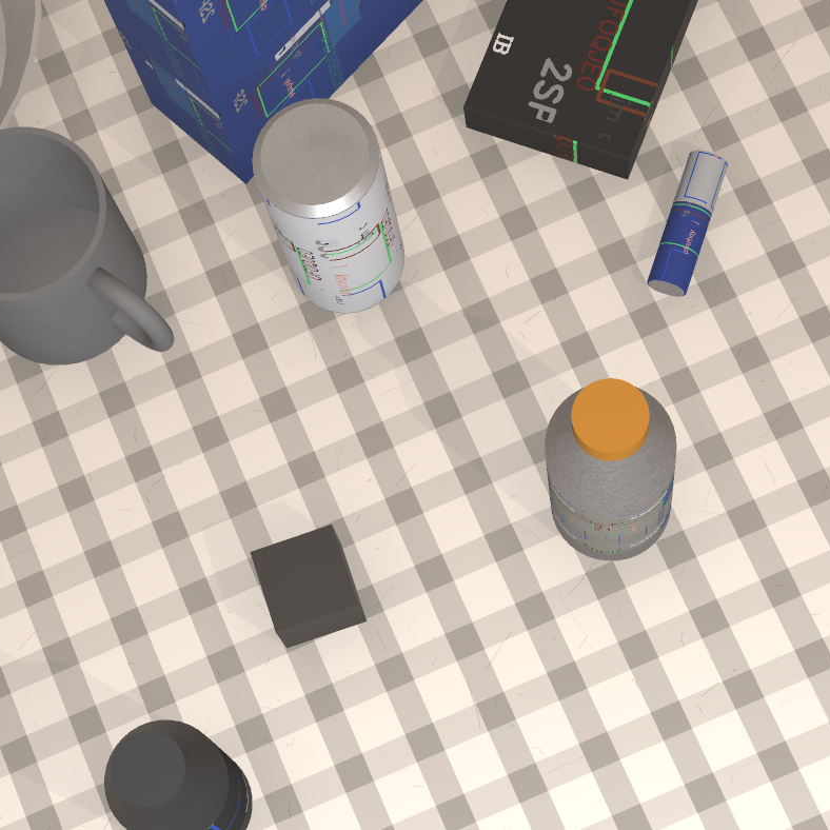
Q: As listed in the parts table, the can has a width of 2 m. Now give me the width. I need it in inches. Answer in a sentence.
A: It looks closer to 2 inches, so I'd double-check that 2 m.
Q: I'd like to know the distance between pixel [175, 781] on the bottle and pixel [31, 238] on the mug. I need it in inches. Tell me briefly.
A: roughly 12.2 inches
